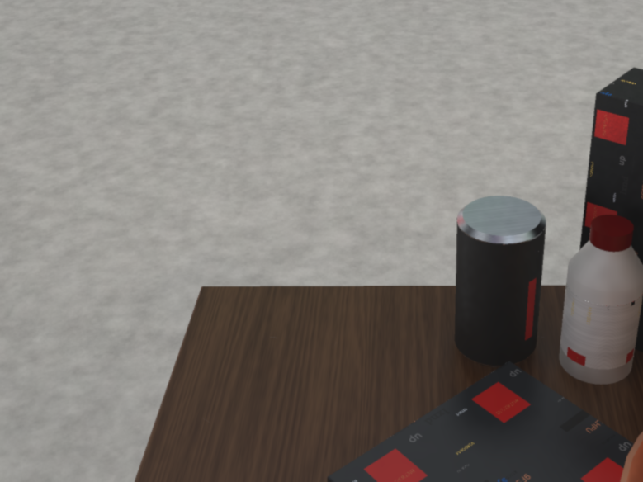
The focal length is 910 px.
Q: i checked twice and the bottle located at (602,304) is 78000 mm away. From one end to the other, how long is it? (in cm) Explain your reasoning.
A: 78000 mm can't be right, so I'll go by the picture.
Distance from the camera: about 67.3 cm
Edges: (590, 382), (614, 215)
Span in pixels = sqrt((614 - 590)^2 + (382 - 215)^2) = 169 px
Physical span = distance from the camera * span in pixels / focal length = 67.3 * 169 / 910 = 12.5 cm
